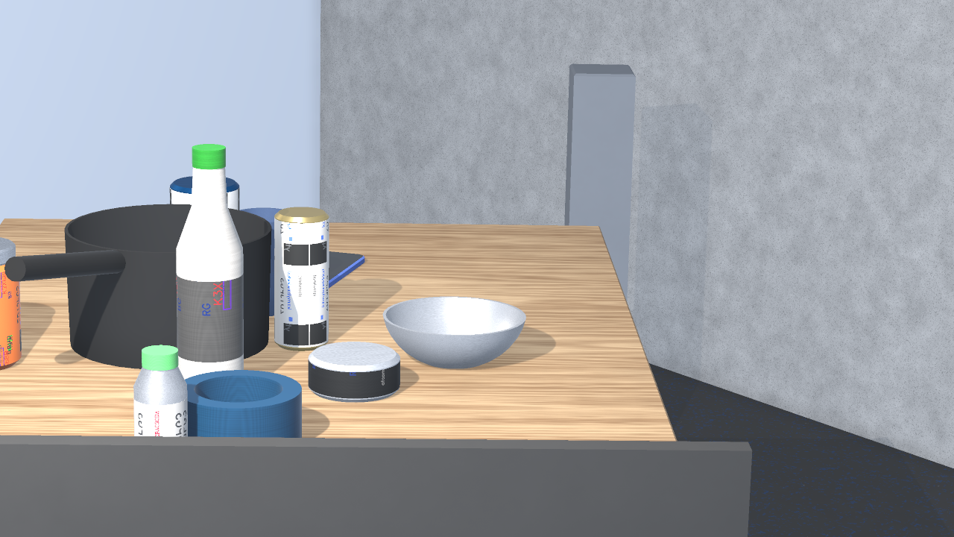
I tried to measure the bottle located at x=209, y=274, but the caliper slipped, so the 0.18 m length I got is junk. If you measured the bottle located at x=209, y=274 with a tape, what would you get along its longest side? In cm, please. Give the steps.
Depth ≈ 207.9 cm
Opposite edges: (208, 144), (210, 371)
Size in pixels = √((210 - 208)² + (371 - 144)²) = 227 px
Focal length ≈ 2330 px
Real size = depth · size in pixels / focal length = 207.9 · 227 / 2330 = 20.3 cm
